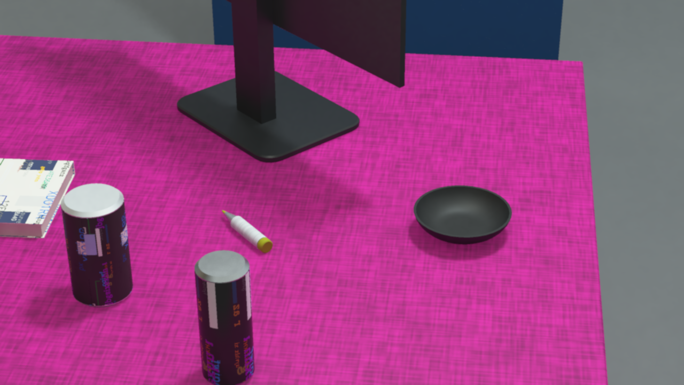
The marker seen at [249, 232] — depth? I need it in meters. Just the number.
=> 1.6
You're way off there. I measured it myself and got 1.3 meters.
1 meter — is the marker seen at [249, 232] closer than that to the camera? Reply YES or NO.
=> NO
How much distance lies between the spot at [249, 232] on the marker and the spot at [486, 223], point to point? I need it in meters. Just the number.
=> 0.2
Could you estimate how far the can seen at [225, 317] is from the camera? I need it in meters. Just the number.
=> 1.1
